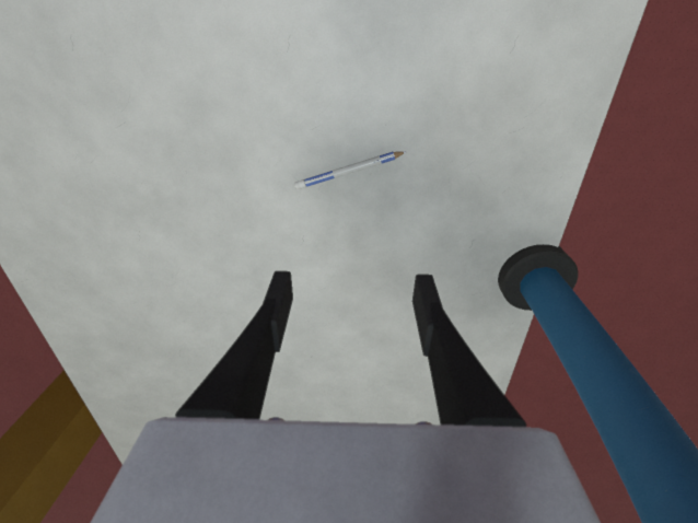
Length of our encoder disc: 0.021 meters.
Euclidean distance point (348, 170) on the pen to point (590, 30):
0.252 meters
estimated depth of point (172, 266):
0.469 meters
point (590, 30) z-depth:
0.315 meters
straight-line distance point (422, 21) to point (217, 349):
0.504 meters
